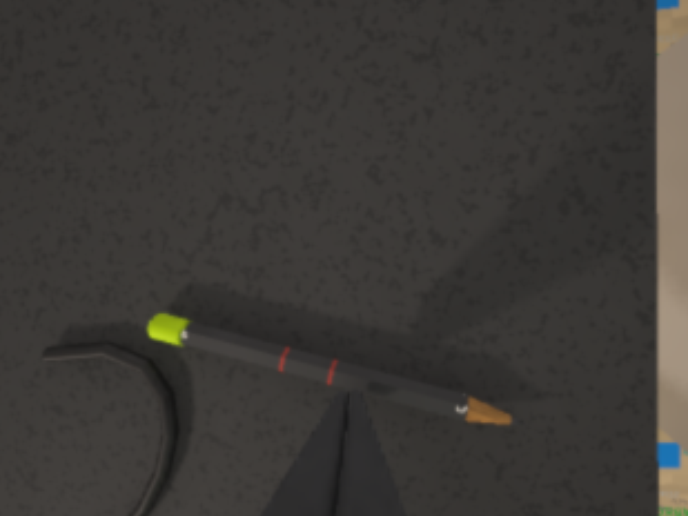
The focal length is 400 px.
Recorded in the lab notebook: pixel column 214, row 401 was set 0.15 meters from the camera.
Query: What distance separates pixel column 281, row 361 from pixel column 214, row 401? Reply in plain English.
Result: Straight line: 0.035 meters.
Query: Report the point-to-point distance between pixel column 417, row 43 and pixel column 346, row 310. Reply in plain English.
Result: Straight line: 0.089 meters.
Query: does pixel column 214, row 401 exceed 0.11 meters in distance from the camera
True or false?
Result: True
